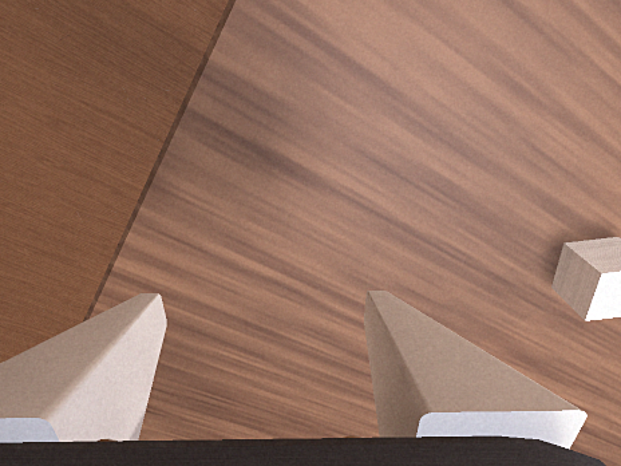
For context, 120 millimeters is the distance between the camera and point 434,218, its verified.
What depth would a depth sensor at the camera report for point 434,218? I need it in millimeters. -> 120 millimeters
